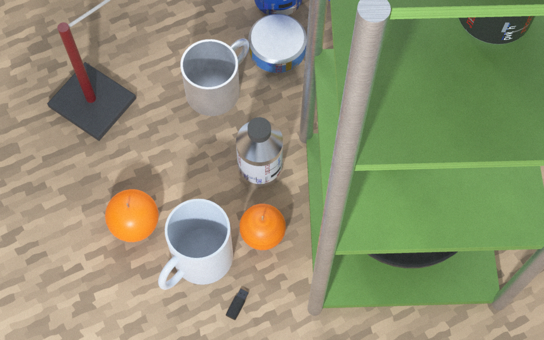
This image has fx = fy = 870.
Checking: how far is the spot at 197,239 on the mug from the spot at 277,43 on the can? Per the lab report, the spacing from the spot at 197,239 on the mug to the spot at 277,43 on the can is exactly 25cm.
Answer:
25cm
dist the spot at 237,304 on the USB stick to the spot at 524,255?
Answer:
31.5cm
